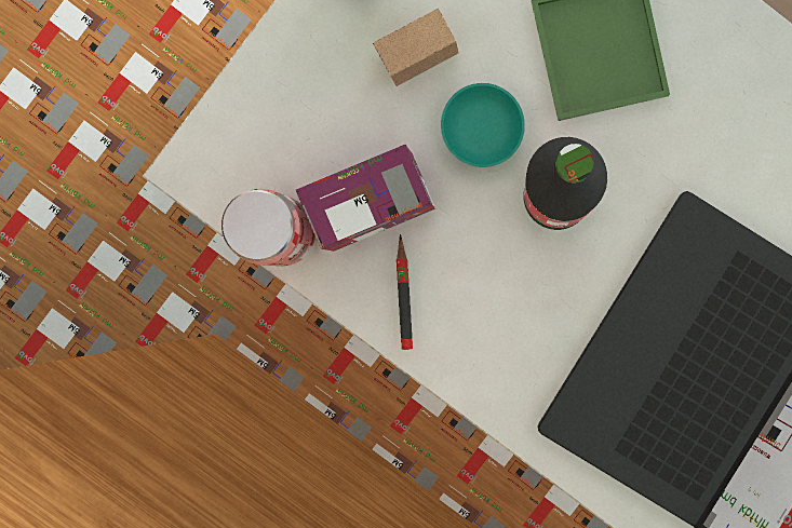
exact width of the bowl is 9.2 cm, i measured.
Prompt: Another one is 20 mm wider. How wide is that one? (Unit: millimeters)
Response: 112 mm

